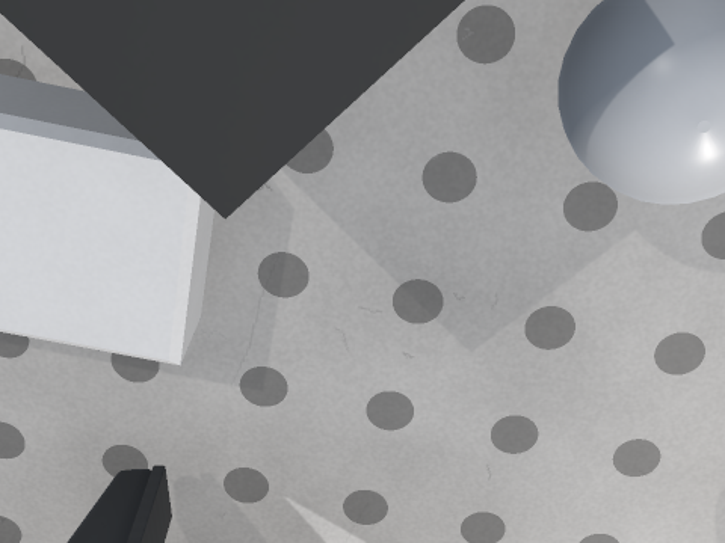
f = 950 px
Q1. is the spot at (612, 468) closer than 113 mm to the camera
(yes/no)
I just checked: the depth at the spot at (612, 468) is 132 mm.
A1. No

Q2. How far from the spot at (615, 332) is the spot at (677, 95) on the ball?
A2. I get 44 mm.

